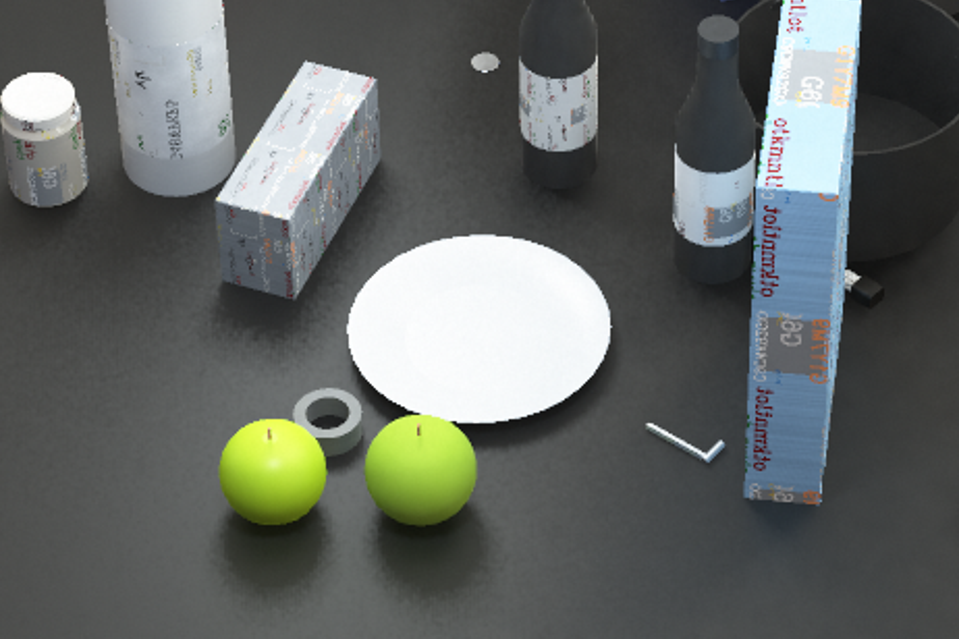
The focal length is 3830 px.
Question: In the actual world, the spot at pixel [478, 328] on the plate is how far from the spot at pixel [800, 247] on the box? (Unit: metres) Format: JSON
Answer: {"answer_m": 0.38}

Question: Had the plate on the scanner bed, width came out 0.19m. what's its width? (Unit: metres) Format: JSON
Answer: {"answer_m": 0.19}

